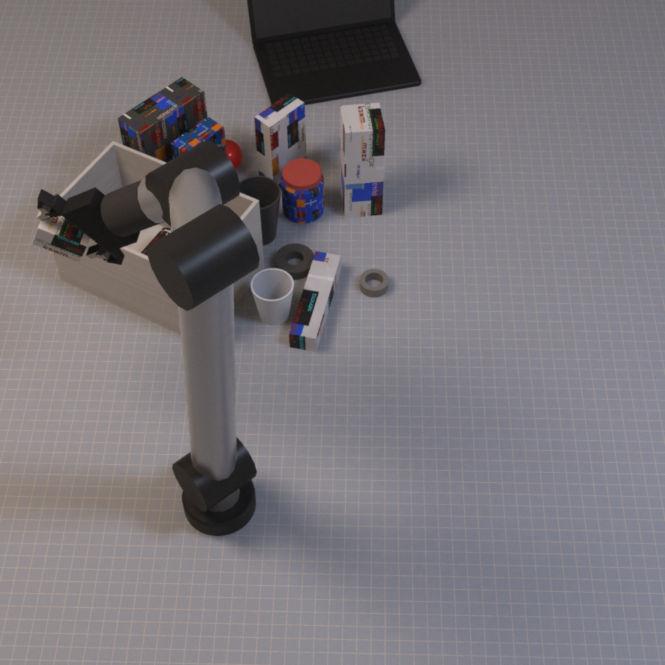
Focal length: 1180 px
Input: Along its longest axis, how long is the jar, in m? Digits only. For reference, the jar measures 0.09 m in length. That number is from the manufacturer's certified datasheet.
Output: 0.09
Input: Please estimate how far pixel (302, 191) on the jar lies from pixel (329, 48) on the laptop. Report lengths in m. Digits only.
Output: 0.38
